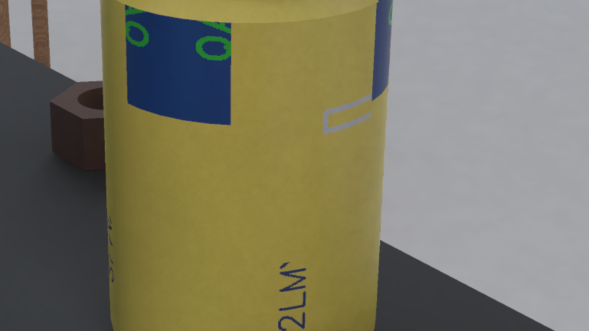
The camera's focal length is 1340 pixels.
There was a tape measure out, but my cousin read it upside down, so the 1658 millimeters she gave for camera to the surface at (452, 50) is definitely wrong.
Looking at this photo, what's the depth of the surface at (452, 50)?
Roughly 2815 millimeters from the viewpoint.
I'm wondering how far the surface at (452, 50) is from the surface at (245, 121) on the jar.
About 2587 millimeters apart.
